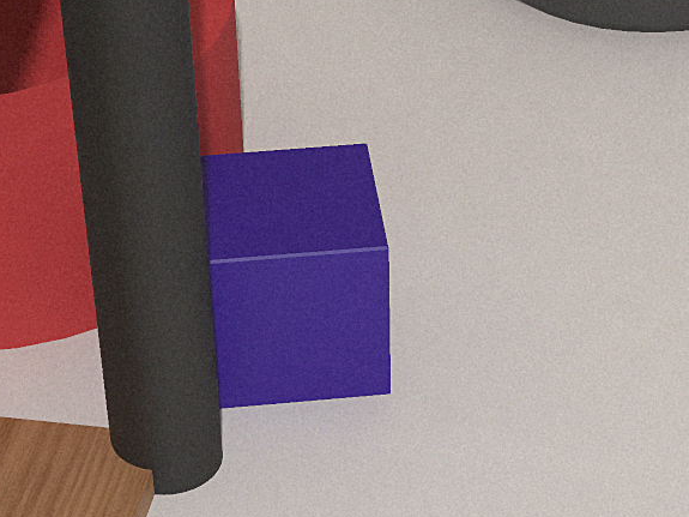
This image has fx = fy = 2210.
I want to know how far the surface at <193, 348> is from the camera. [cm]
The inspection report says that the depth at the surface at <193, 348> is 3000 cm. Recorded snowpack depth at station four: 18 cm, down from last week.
3000 cm can't be right. It looks like about 38.7 cm.
